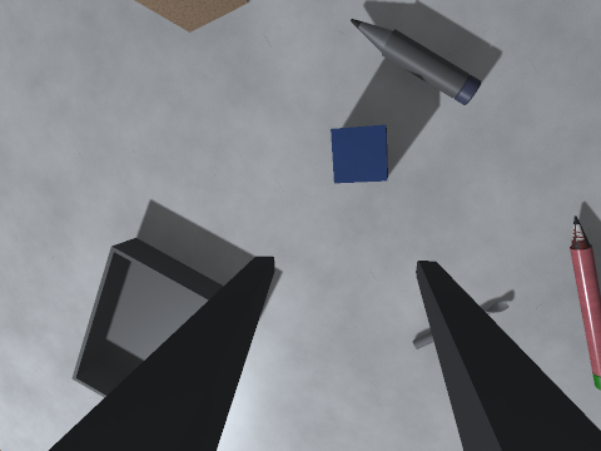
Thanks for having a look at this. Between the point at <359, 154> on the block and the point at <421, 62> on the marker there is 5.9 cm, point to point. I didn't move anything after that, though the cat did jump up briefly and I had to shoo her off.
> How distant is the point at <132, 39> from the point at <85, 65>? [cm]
About 4.1 cm.
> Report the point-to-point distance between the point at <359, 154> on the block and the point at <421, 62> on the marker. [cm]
5.9 cm.
